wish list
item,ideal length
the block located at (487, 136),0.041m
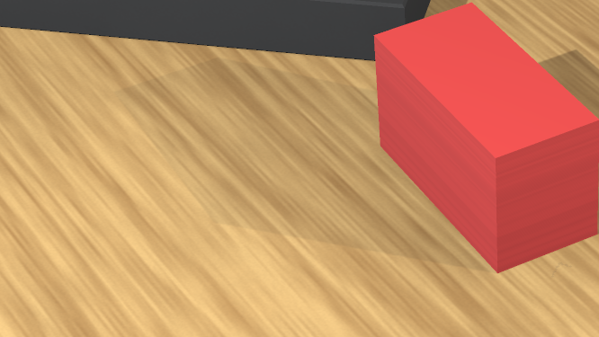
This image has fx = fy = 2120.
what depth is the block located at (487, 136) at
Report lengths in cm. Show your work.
Real span ≈ 7.5 cm
Edge pixels: (393, 28), (586, 237)
Span in the image = √((586 - 393)² + (237 - 28)²) = 284 px
Depth = focal length · real span / span in the image = 2120 · 7.5 / 284 = 56.0 cm
